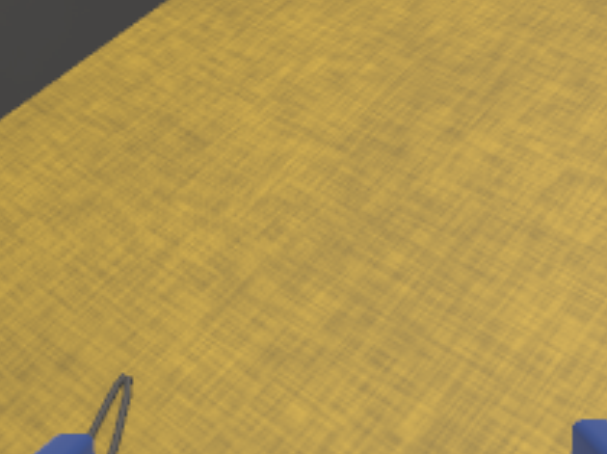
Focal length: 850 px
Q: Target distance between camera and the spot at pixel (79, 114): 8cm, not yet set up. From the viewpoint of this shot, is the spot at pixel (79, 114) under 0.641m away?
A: yes
